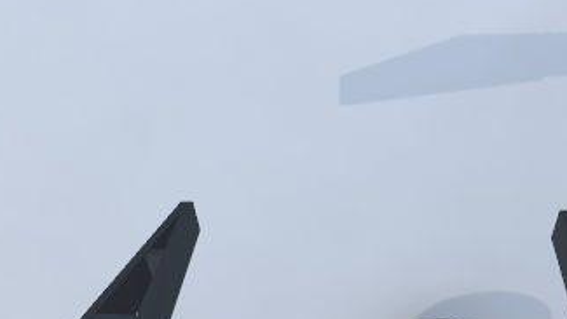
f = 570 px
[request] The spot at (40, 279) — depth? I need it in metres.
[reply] 0.215
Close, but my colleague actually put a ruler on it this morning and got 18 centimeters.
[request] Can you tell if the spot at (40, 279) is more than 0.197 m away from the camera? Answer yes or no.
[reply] no
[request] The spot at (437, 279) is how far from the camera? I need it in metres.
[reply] 0.171
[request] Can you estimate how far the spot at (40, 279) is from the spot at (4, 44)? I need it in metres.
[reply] 0.076
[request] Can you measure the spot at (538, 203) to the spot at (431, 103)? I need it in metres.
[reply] 0.046
